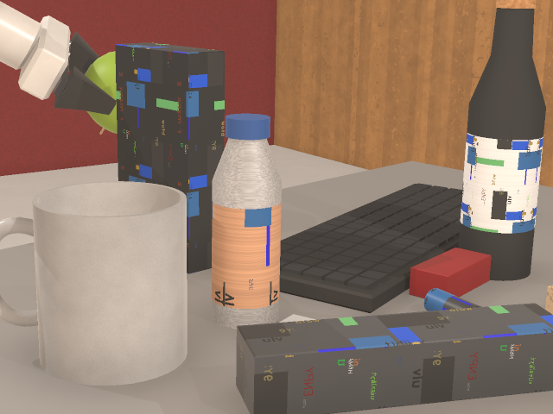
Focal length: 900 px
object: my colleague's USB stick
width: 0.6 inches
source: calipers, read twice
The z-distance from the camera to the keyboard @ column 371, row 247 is 29.5 inches.
